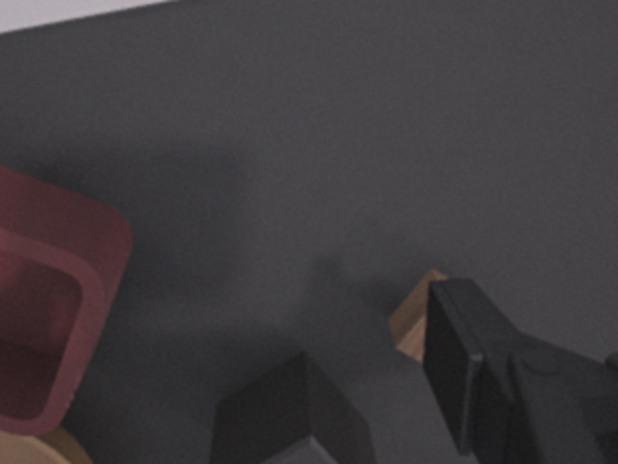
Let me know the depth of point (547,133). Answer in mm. 183 mm.
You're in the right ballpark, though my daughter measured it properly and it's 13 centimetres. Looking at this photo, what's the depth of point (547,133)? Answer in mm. 130 mm.
